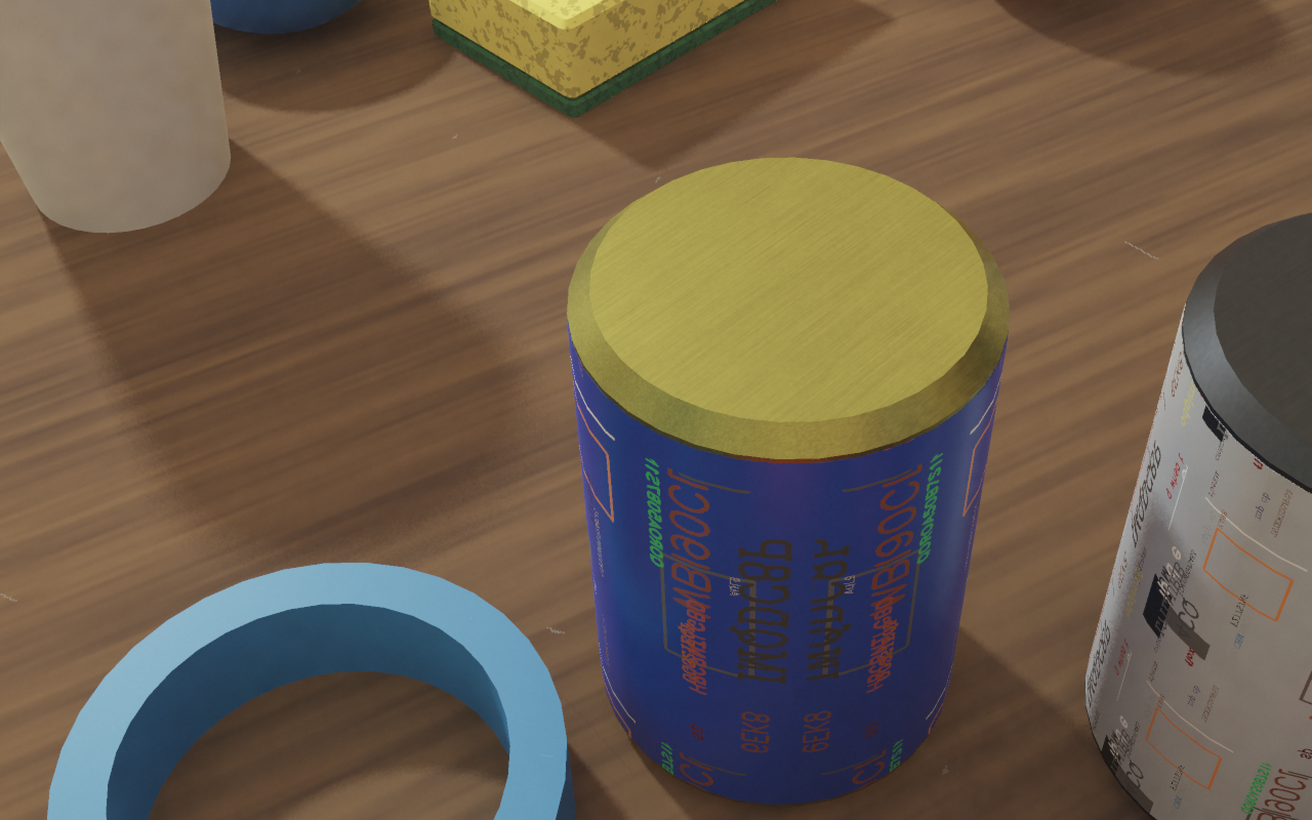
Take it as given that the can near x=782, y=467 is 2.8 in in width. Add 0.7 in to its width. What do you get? 3.5 in
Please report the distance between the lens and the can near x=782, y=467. Around 9.9 in
